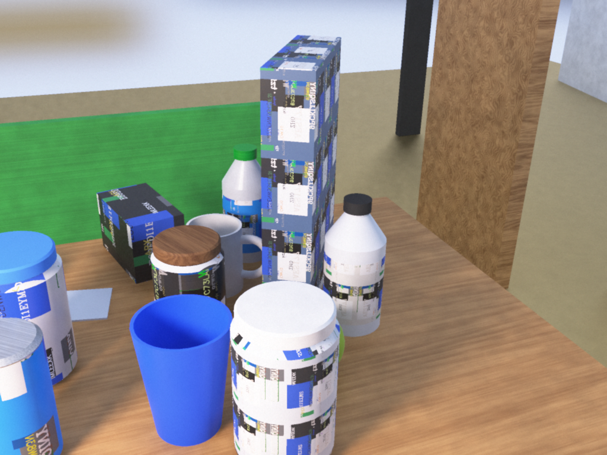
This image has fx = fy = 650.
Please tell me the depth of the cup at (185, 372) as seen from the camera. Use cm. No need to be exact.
52 cm.
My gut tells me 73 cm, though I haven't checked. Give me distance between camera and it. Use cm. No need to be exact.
52 cm.
